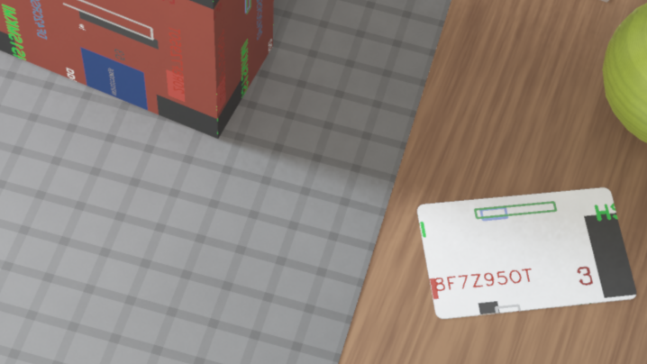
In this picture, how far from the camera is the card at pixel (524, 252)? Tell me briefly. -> It's 0.629 metres away.
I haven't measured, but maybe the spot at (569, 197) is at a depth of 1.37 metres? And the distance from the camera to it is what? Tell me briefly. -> About 0.643 metres.
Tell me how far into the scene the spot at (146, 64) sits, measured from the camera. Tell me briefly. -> Approximately 0.625 metres.
